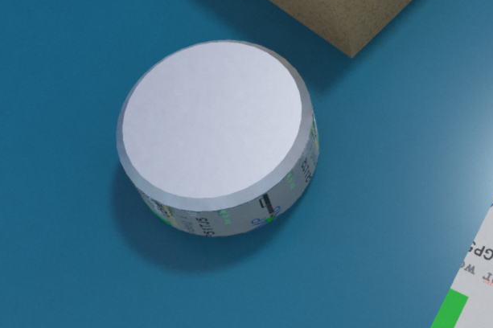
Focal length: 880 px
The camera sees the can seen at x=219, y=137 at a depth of 36.9 centimeters.
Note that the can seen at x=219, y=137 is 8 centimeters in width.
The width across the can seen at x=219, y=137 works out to 8 centimeters.
